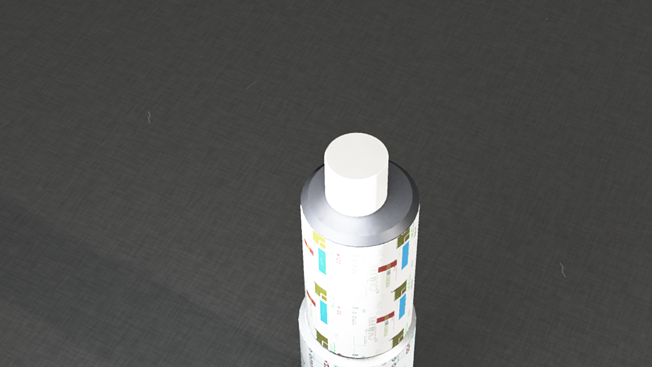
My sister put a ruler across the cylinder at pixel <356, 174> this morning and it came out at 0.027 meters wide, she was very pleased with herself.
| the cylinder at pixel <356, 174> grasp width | 0.027 meters |
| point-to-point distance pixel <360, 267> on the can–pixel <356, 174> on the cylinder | 0.048 meters |
